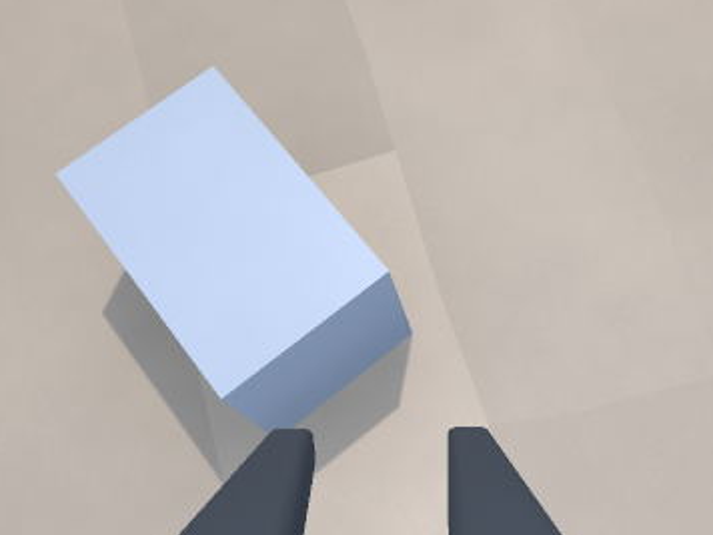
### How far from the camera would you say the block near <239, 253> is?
About 168 mm

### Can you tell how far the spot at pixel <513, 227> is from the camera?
About 200 mm

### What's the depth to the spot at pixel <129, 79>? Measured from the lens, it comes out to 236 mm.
236 mm

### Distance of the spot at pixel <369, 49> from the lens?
About 227 mm

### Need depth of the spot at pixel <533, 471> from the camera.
About 178 mm

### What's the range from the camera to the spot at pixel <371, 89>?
About 222 mm

